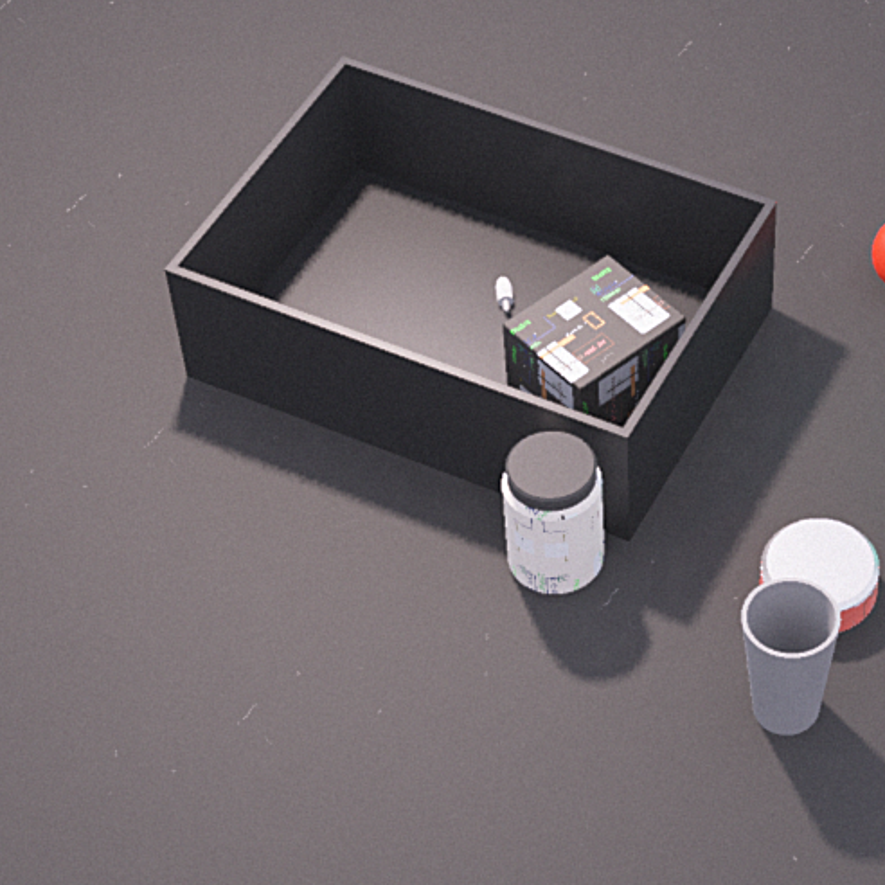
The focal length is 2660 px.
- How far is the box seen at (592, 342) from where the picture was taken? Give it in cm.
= 199
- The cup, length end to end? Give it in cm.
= 11
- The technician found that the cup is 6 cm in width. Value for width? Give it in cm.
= 6
